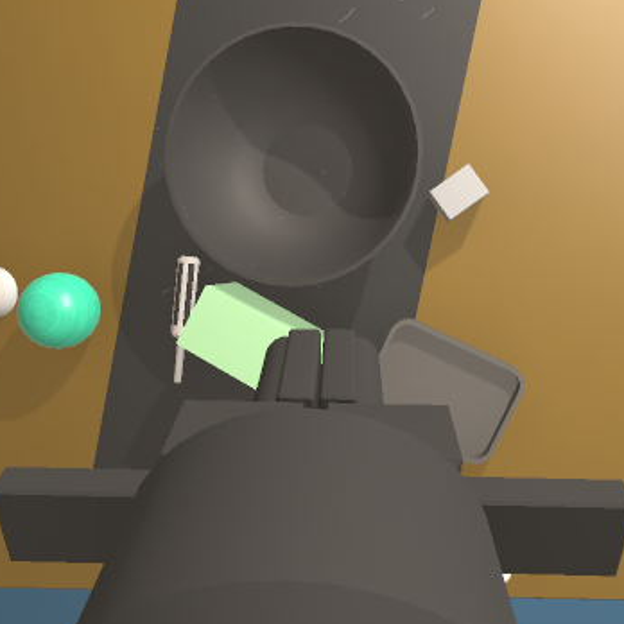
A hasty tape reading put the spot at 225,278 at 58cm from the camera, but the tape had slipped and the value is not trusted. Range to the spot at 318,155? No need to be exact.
44cm.

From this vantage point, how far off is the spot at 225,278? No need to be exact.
46cm.

